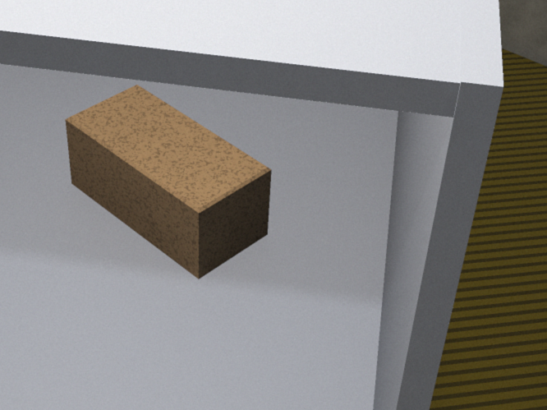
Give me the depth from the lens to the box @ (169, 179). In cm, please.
Roughly 29.2 cm.
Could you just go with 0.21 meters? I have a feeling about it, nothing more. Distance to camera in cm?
Roughly 29.2 cm.
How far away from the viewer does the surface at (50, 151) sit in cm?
Roughly 34.4 cm.
